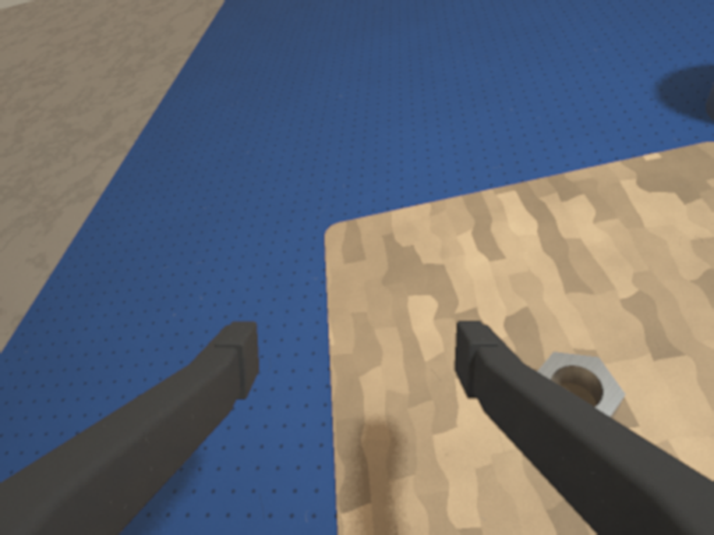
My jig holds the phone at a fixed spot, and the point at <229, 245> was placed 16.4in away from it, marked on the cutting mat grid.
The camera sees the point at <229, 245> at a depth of 16.4in.
